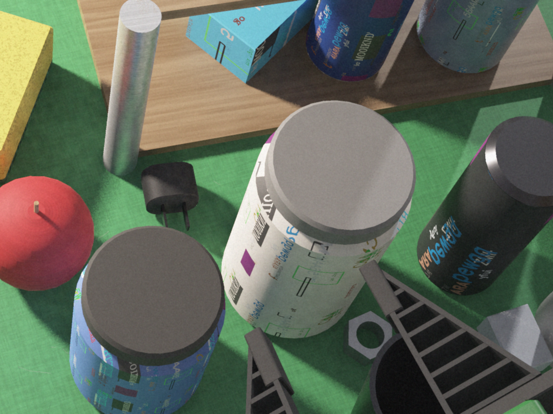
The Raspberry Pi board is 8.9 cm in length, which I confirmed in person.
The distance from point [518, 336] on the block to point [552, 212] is 10.5 cm.
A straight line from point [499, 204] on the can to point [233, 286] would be 15.6 cm long.
